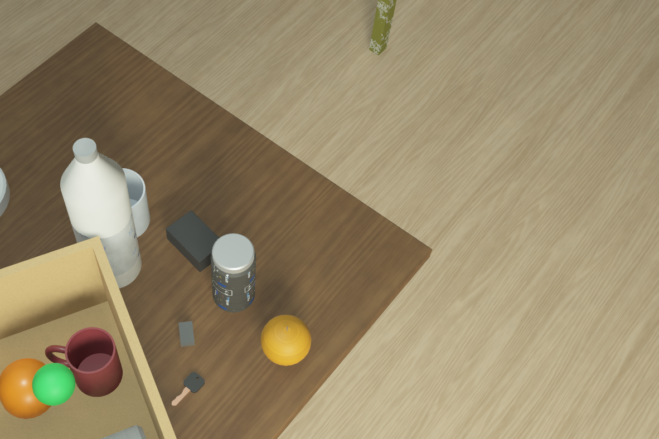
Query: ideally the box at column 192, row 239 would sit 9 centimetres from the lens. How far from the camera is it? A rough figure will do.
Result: The camera sees the box at column 192, row 239 at a depth of 139 centimetres.
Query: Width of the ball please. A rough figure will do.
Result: The width across the ball works out to 5 centimetres.
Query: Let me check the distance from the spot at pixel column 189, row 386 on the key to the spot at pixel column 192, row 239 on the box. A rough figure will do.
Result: A straight line from the spot at pixel column 189, row 386 on the key to the spot at pixel column 192, row 239 on the box would be 23 centimetres long.
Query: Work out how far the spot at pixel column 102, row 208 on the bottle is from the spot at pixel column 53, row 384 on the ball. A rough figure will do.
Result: The vector from the spot at pixel column 102, row 208 on the bottle to the spot at pixel column 53, row 384 on the ball has a length of 24 centimetres.
